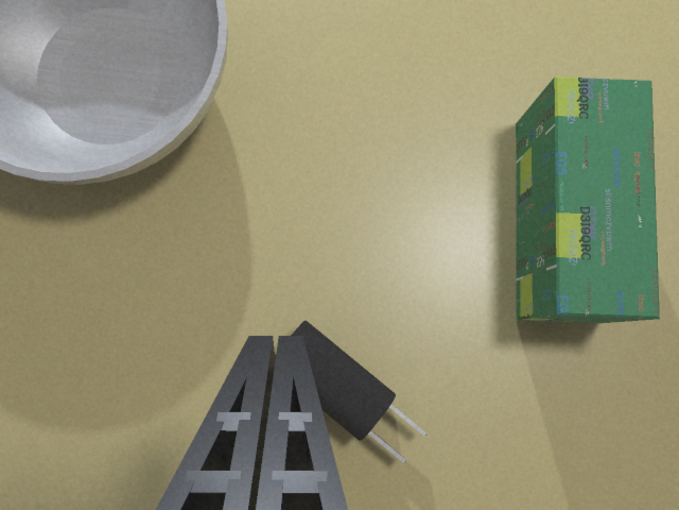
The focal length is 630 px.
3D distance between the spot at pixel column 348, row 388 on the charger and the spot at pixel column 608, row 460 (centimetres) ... 11.3
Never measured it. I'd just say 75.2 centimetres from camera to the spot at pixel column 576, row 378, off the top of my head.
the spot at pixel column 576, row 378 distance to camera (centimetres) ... 26
